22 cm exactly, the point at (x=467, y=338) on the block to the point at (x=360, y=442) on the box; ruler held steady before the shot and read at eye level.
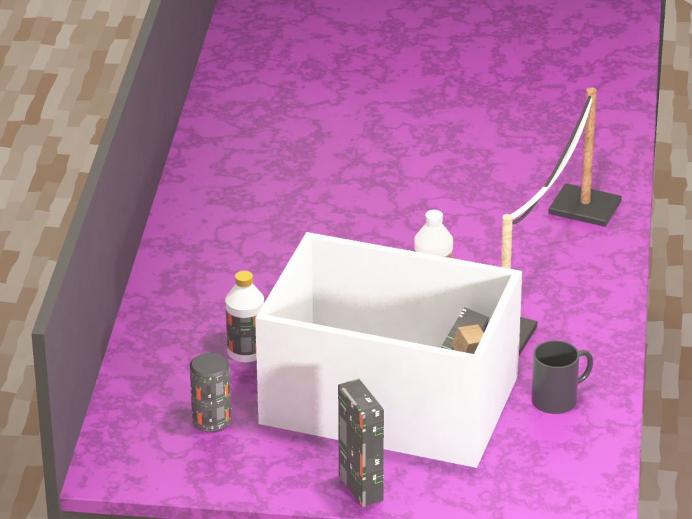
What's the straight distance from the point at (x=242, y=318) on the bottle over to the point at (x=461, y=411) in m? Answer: 0.36m
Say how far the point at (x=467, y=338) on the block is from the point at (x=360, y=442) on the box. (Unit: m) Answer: 0.22m
